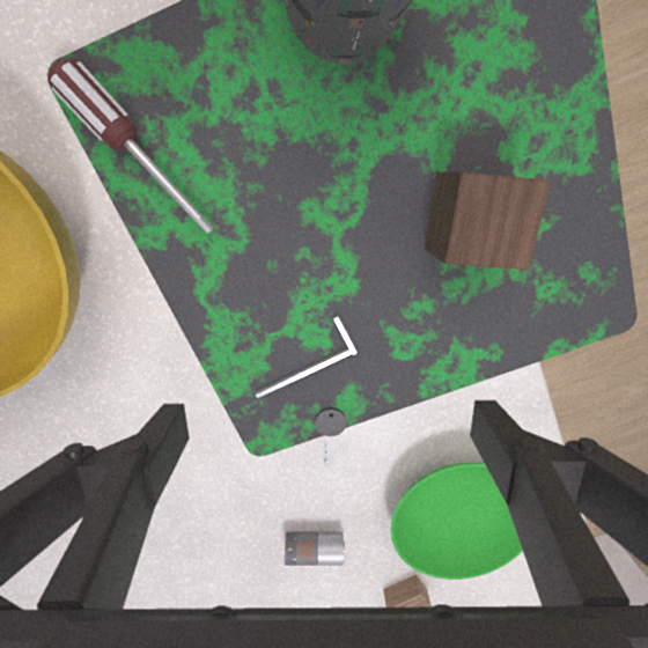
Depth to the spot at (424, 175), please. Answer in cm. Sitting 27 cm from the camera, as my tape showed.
27 centimeters

